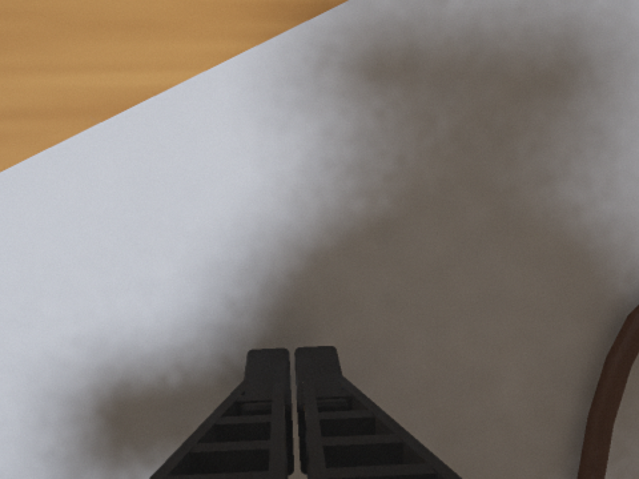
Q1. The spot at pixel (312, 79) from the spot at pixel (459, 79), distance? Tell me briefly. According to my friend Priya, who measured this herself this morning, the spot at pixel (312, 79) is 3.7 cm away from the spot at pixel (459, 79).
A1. From the spot at pixel (312, 79) to the spot at pixel (459, 79) it is 3.7 cm.

